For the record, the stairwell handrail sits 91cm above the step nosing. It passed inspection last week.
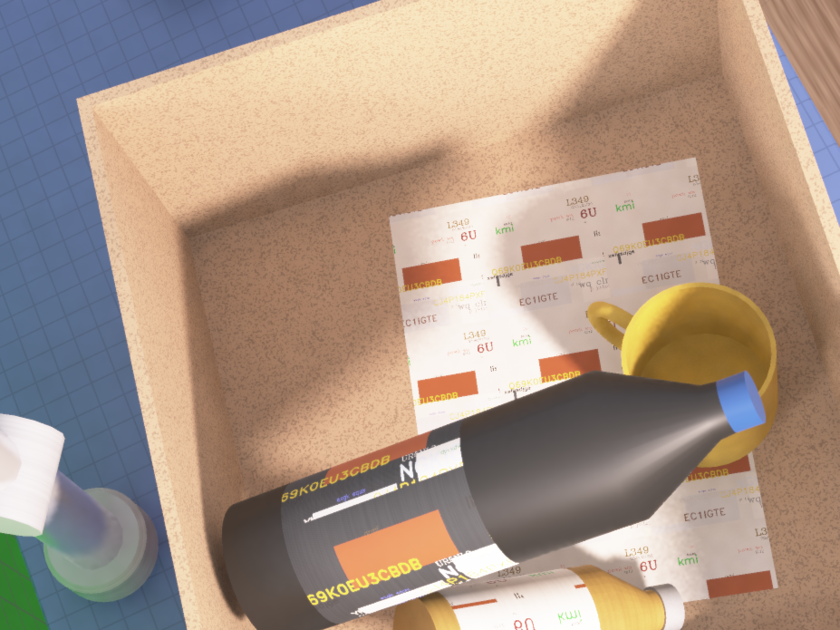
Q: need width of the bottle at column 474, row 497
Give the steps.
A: Distance: about 115.4 cm
Endpoints: (470, 416), (520, 562)
Apparent size = sqrt((520 - 470)^2 + (562 - 416)^2) = 154 px
Focal length: about 2060 px
True size = distance * apparent size / focal length = 115.4 * 154 / 2060 = 8.6 cm
